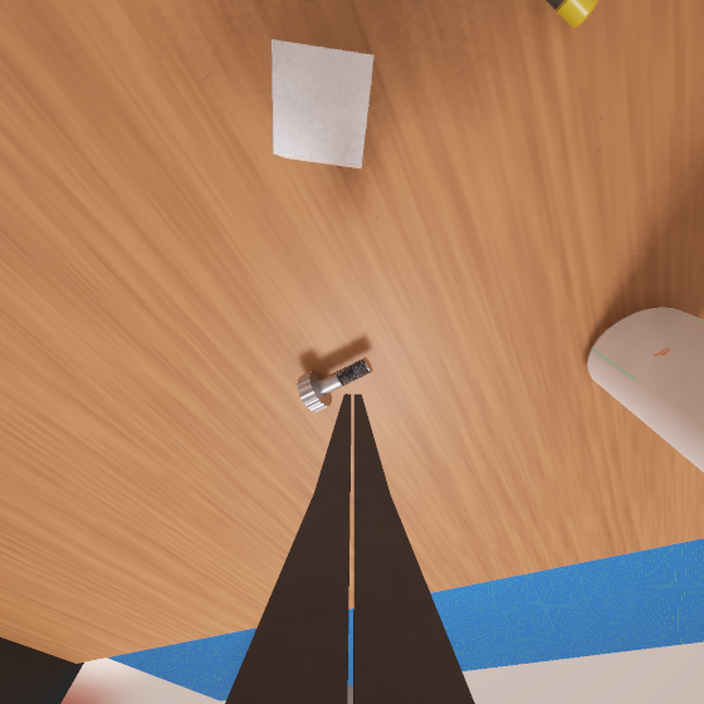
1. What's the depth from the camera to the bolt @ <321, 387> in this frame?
17.1 cm.
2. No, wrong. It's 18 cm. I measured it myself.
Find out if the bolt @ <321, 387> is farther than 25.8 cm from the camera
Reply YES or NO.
NO
